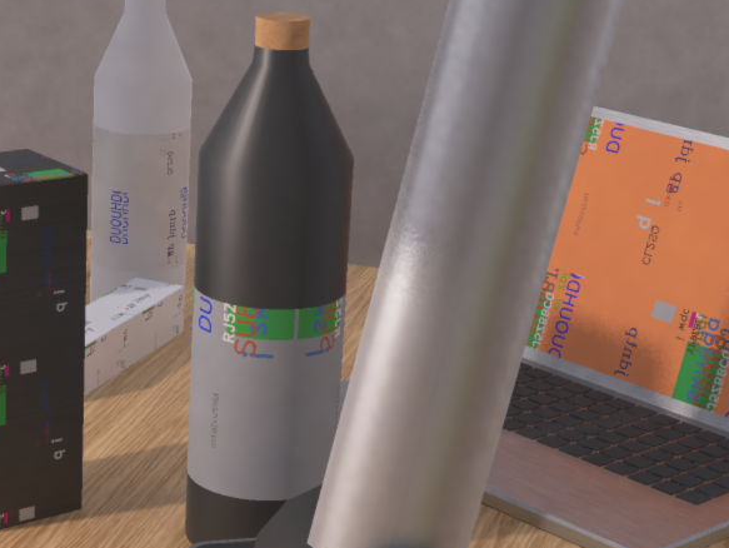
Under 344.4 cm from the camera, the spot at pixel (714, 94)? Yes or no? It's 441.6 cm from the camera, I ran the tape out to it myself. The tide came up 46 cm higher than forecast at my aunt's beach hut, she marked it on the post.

No

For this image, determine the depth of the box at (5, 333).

About 113.3 cm

